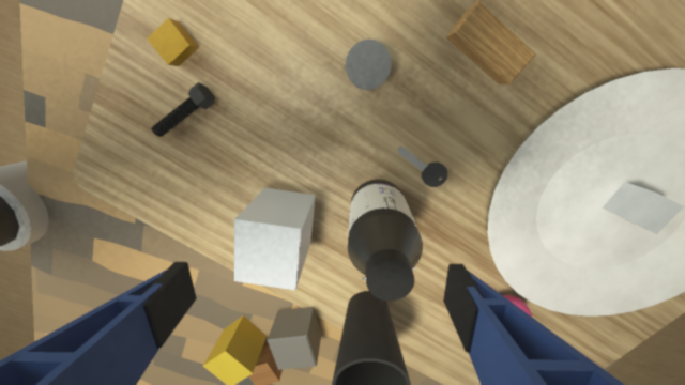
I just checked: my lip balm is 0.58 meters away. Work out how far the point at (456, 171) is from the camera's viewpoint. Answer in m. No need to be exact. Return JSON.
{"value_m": 0.27}
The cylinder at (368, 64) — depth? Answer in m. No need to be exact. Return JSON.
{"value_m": 0.2}
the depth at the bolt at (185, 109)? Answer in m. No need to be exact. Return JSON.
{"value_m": 0.25}
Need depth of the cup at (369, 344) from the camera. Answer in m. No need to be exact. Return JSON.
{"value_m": 0.25}
